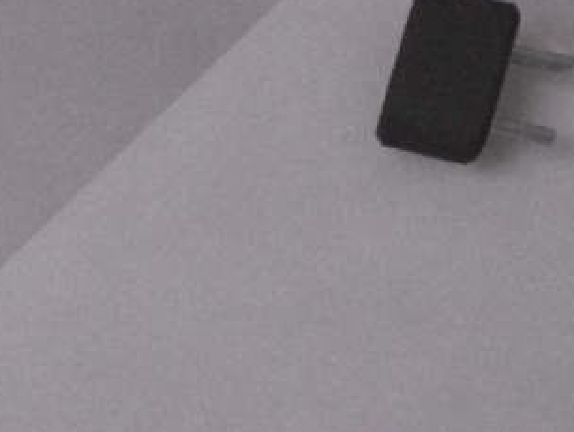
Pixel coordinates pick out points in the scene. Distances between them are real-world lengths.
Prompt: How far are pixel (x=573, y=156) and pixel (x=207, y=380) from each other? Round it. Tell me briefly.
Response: Just about 4 in.

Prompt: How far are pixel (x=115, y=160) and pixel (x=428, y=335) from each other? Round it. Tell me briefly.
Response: About 4 in.

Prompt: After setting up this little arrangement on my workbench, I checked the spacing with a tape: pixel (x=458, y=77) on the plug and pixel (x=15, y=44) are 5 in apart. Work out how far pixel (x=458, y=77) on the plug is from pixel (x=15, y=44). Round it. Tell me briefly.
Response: Based on your figure, 5 in.

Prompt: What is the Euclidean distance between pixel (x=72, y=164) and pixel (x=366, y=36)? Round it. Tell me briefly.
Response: I get 4 in.

